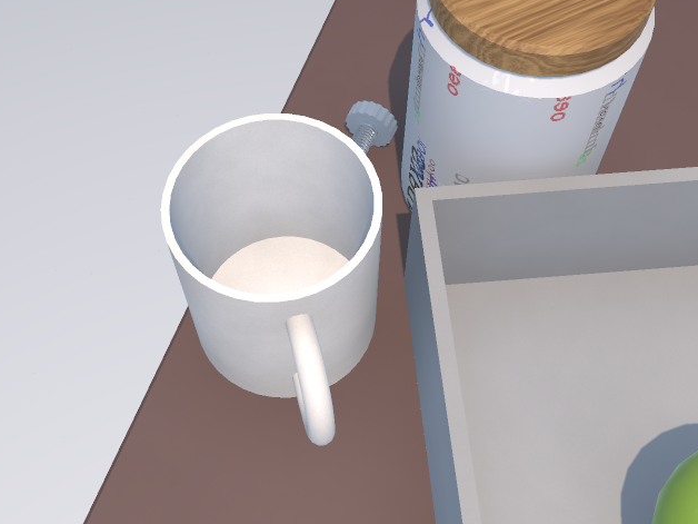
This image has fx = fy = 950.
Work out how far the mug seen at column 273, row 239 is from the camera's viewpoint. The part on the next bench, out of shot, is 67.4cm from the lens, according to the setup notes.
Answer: It's roughly 43.3cm from the lens.
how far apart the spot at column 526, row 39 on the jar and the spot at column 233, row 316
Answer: Close to 13.7cm.
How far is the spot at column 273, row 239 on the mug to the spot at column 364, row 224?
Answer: Roughly 6.6cm.
